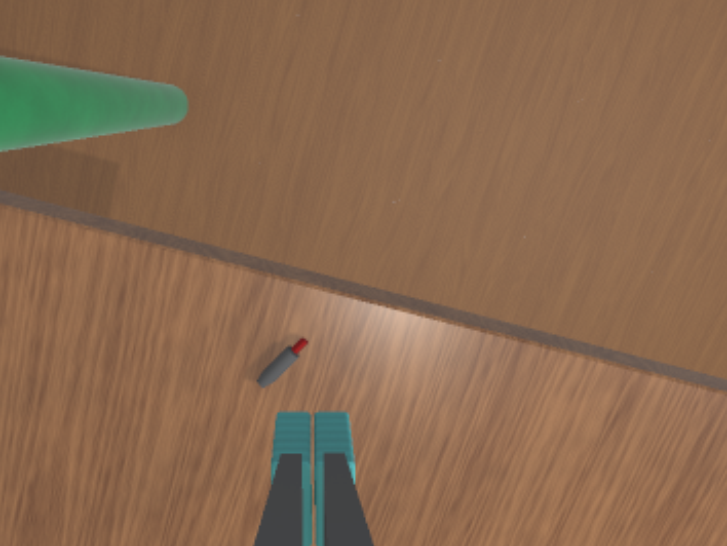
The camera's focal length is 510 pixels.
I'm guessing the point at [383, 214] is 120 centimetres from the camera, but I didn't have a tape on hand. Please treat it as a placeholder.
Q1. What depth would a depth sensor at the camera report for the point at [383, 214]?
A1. 124 centimetres

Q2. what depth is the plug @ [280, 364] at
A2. 32 centimetres

